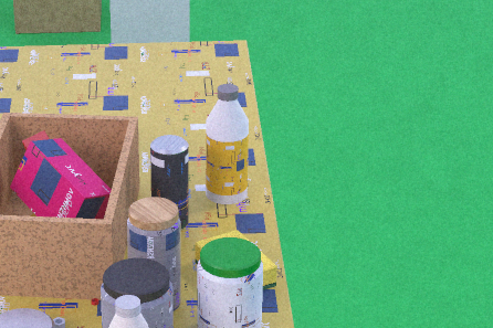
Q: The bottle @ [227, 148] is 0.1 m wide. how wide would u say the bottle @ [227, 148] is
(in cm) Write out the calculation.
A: Real size: about 10.0 cm (as stated)
There's nothing to calculate: the width is 10.0 cm.
